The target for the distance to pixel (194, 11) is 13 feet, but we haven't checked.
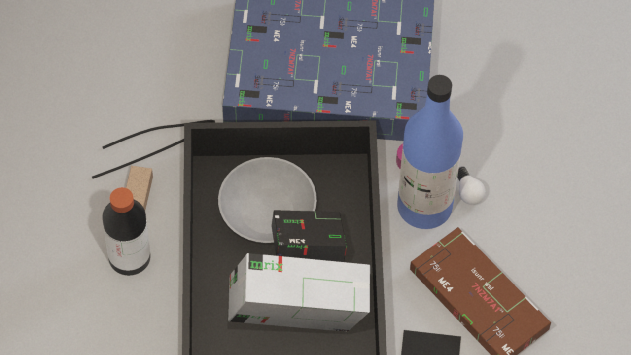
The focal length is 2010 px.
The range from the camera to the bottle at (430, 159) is 8.4 feet.
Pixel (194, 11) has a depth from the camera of 9.5 feet.
